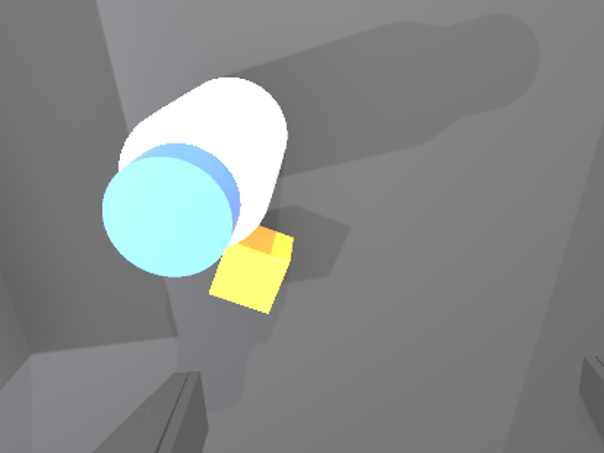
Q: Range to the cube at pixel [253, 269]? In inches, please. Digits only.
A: 7.9
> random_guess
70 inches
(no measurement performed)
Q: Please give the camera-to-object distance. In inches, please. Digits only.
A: 7.9
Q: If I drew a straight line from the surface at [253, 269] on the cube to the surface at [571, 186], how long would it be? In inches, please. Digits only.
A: 5.2
